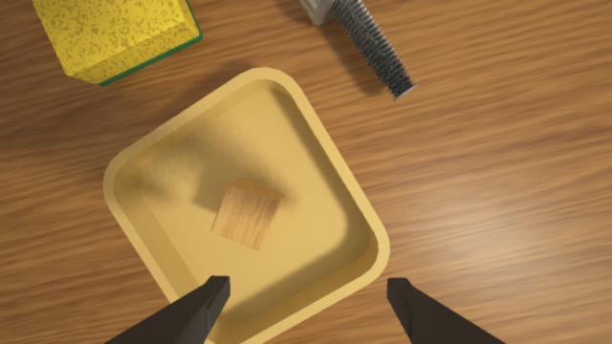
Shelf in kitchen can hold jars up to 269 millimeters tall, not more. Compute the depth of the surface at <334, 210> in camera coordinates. About 209 millimeters from the camera.
